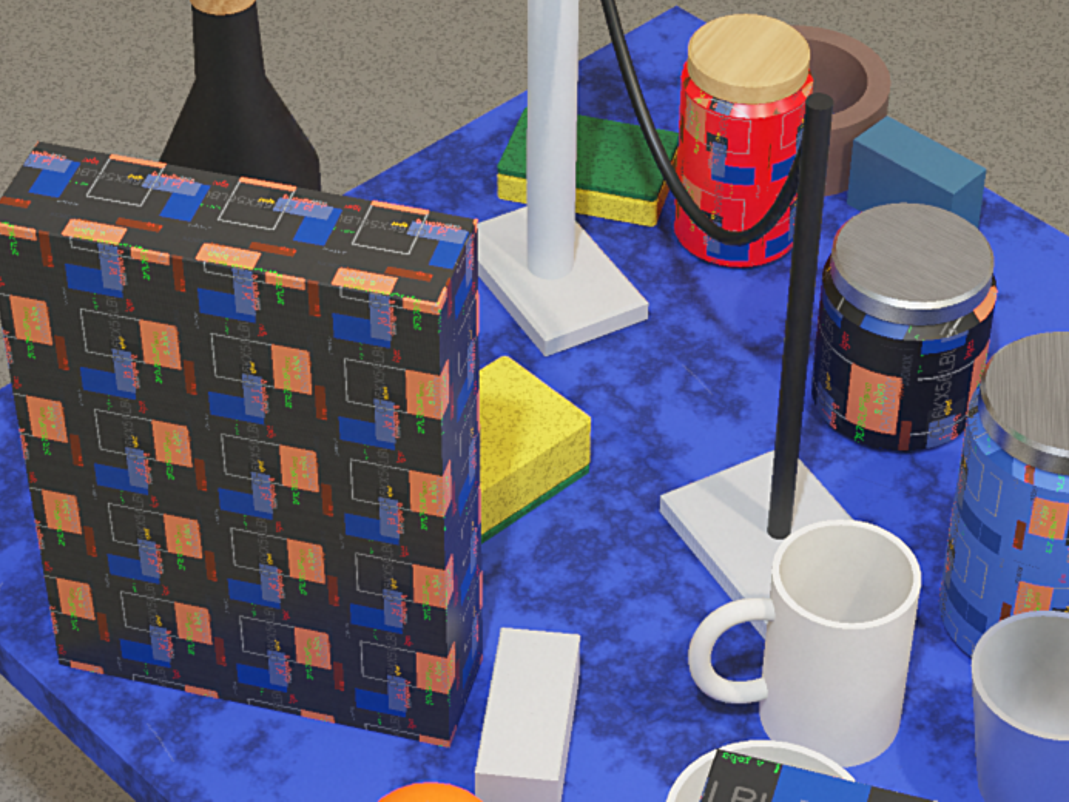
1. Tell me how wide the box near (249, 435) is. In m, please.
Maybe 0.204 m.
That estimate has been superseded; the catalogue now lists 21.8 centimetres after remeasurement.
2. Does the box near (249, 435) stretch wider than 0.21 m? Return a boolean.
true
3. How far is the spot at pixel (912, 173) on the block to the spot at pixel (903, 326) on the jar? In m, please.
Straight line: 0.191 m.
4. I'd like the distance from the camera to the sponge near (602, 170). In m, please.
The depth is 1.627 m.
